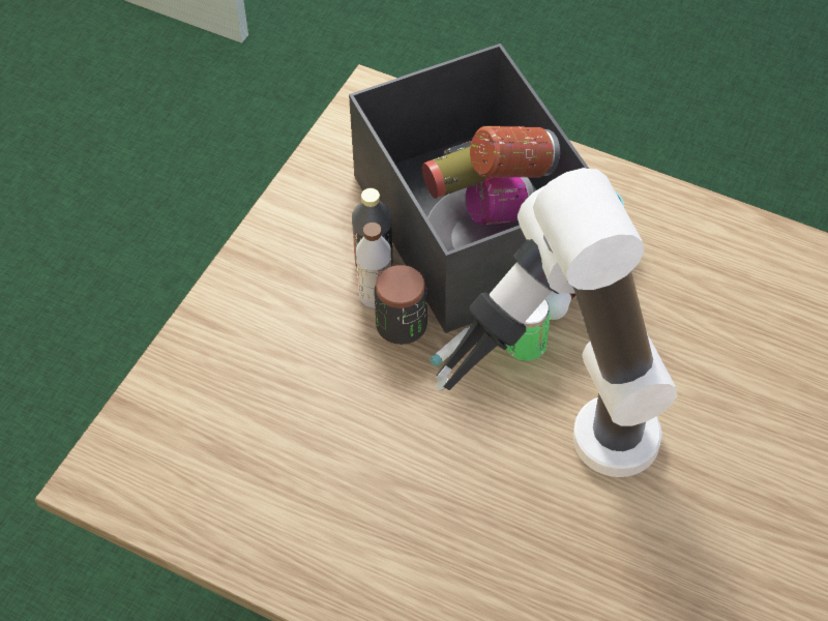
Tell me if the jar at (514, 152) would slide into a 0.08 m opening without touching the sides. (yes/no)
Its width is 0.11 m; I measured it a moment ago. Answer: no
